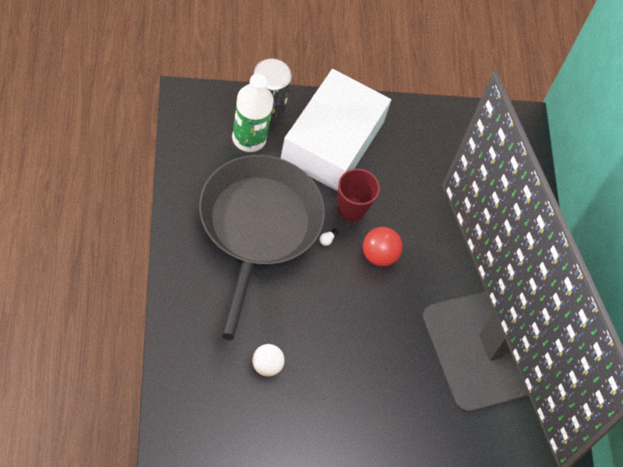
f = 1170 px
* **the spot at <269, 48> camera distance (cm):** 339
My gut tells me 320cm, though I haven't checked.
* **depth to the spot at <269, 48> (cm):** 339
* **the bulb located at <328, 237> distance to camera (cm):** 225
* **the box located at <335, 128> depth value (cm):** 230
